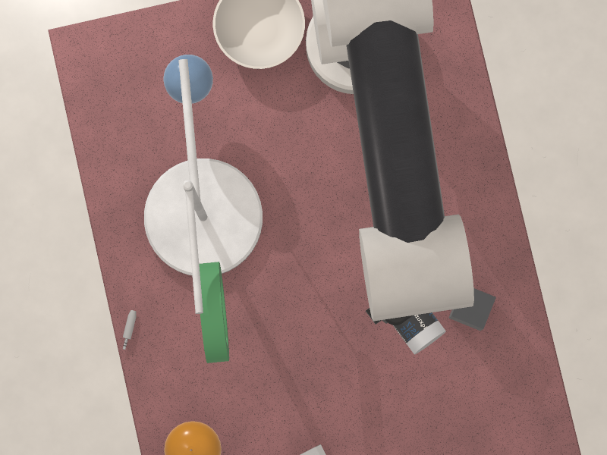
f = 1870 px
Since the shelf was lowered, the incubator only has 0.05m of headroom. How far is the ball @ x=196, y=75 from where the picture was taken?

2.23m

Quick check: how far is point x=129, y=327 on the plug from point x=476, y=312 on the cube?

0.43m

